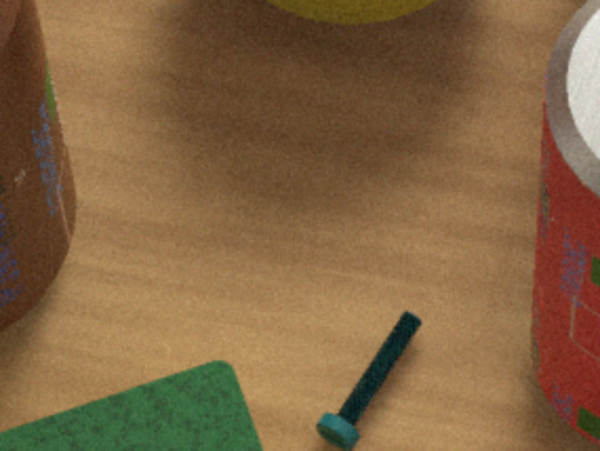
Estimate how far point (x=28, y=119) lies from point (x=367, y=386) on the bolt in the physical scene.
10.3 cm
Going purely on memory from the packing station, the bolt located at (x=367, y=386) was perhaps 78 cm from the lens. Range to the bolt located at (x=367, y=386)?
81.8 cm
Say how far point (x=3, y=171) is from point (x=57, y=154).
3.5 cm
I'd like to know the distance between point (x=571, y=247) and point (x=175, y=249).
13.3 cm
